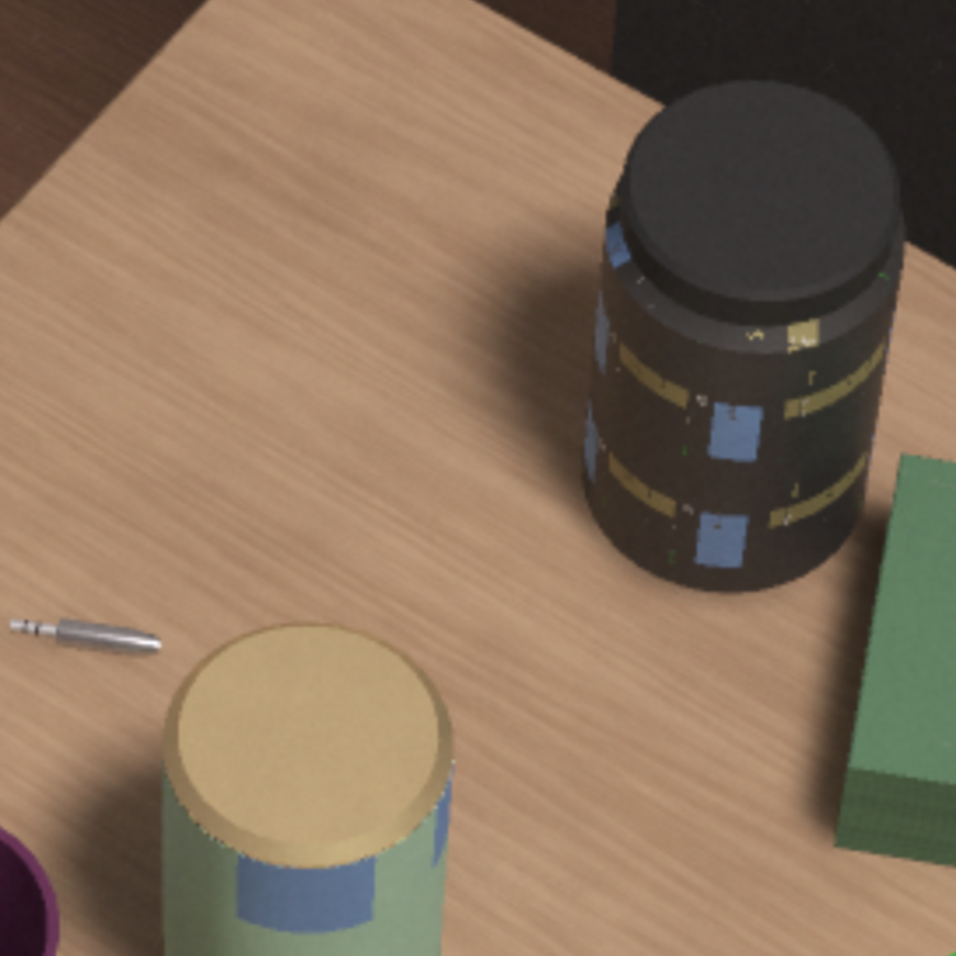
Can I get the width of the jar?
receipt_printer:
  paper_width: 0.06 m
0.08 m.

